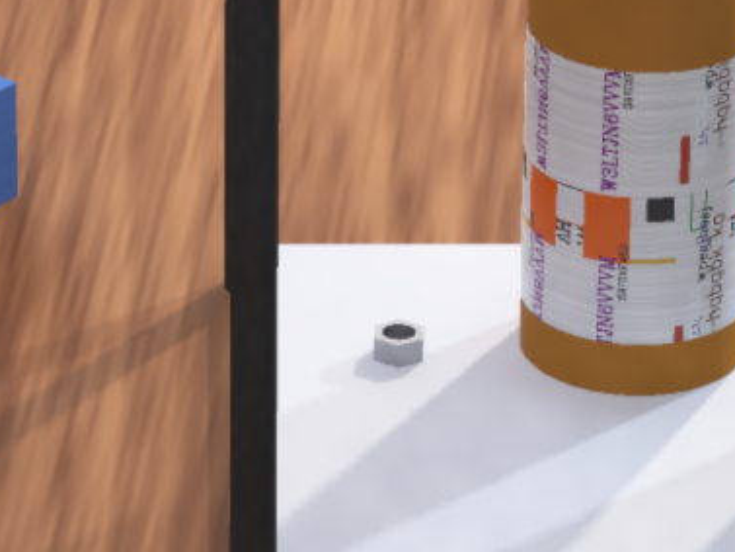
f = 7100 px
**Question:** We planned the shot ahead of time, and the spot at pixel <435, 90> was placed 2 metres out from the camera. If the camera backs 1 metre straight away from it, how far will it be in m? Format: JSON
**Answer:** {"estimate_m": 3}

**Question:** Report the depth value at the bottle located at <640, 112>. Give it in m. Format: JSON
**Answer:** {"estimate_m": 1.78}

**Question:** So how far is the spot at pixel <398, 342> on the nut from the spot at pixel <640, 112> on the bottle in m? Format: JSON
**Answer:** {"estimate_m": 0.1}

